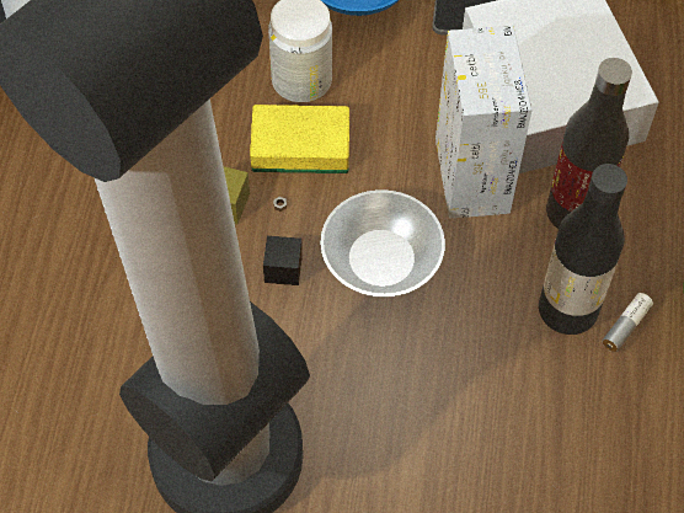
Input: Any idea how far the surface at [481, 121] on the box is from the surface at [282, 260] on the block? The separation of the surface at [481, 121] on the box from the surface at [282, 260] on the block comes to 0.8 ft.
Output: 0.8 ft
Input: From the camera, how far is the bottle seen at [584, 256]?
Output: 4.1 ft
